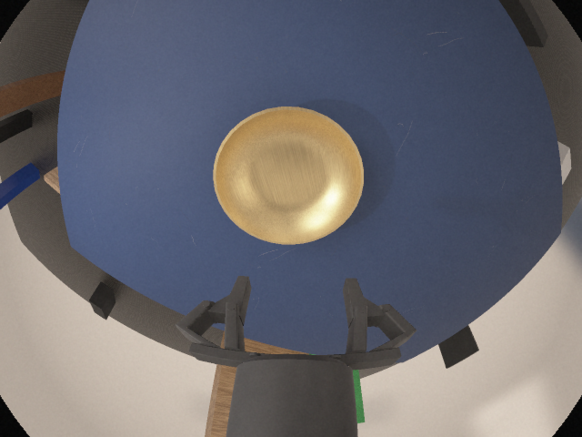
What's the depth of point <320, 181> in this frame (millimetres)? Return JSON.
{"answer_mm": 240}
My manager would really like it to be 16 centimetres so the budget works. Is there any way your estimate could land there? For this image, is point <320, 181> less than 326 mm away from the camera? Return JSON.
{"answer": true}
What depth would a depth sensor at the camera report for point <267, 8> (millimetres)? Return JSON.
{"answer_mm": 134}
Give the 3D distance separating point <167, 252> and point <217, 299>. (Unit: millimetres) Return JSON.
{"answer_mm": 139}
